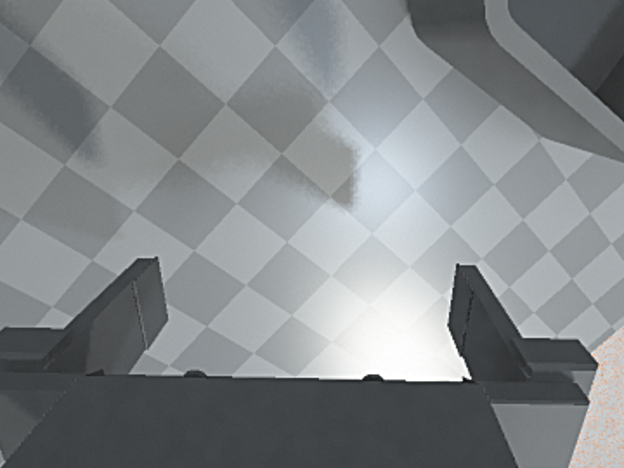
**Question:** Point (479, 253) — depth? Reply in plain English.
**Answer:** It's about 20.5 cm away.

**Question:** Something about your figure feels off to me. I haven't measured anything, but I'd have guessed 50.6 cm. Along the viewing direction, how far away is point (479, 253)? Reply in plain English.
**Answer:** About 20.5 cm from the camera.

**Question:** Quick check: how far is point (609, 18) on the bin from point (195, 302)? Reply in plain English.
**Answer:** Just about 21.3 cm.

